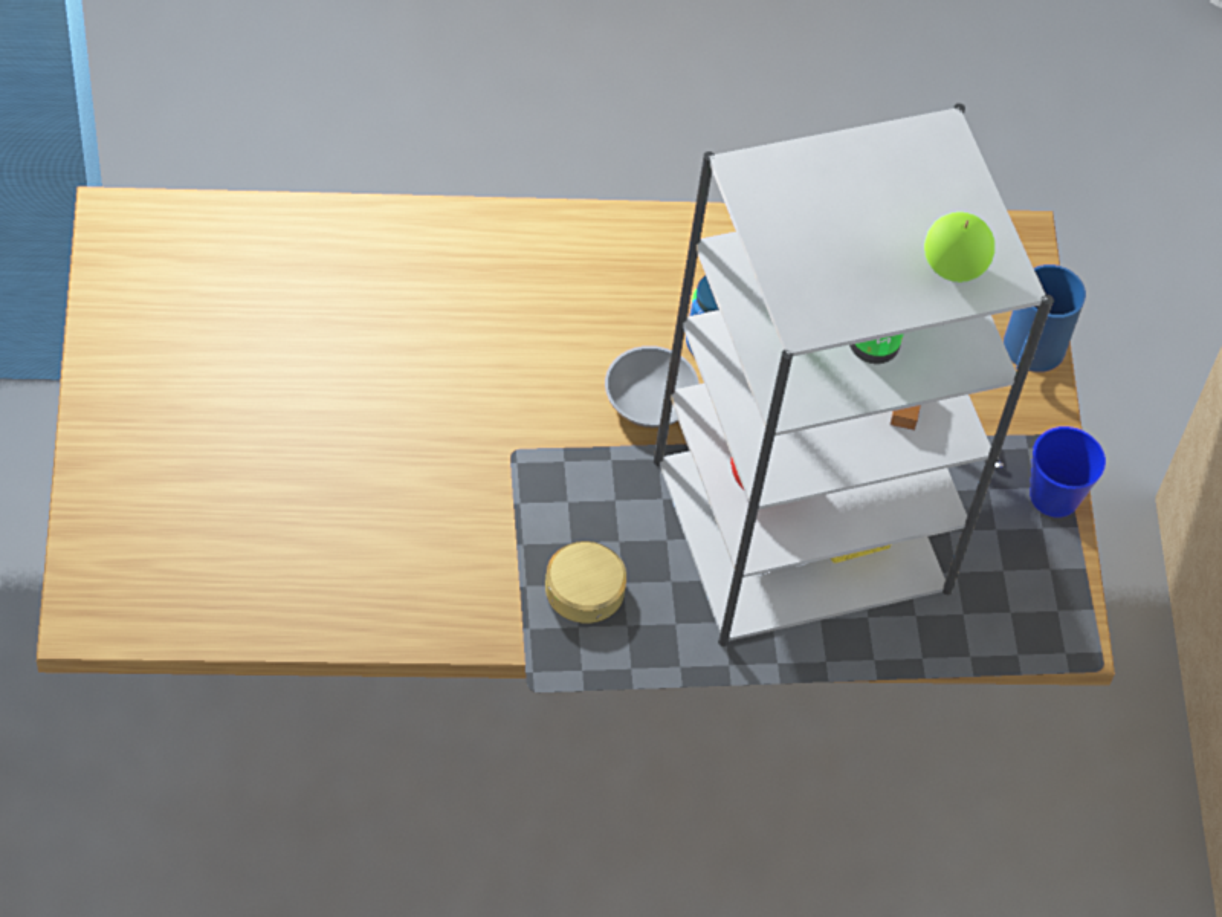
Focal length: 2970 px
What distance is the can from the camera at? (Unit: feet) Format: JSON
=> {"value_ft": 10.3}
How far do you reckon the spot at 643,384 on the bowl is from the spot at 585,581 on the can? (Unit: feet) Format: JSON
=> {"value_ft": 0.9}
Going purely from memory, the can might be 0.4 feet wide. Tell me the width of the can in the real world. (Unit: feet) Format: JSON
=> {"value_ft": 0.3}
